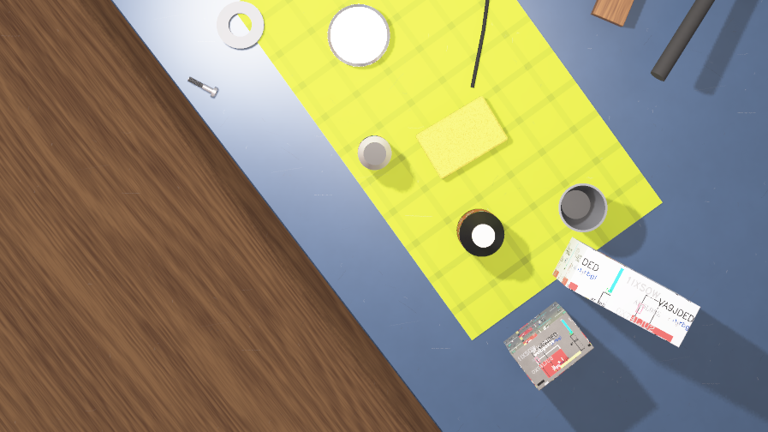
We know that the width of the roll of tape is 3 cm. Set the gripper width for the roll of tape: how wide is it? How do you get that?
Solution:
Actual size ≈ 3.0 cm (your figure)
So the width is 3.0 cm.
